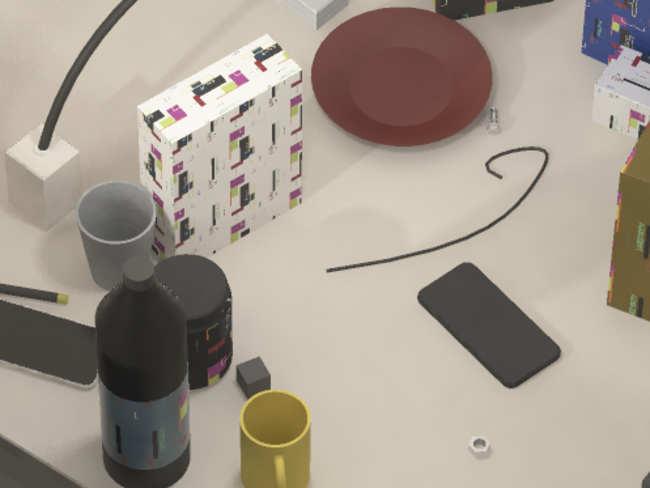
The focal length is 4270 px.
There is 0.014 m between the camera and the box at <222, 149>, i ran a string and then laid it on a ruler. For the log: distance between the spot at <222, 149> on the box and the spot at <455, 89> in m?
0.36 m
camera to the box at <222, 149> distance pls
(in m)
About 4.32 m, going by the photo. Is 0.014 m a typo?
